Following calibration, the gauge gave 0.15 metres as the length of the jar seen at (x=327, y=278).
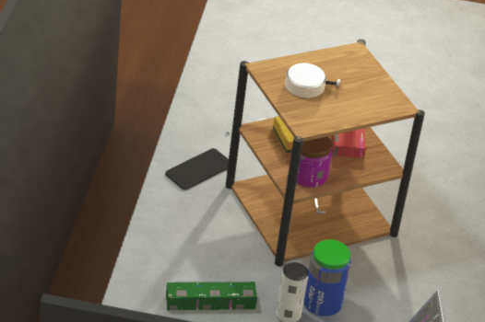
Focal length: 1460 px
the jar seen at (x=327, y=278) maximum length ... 0.15 metres.
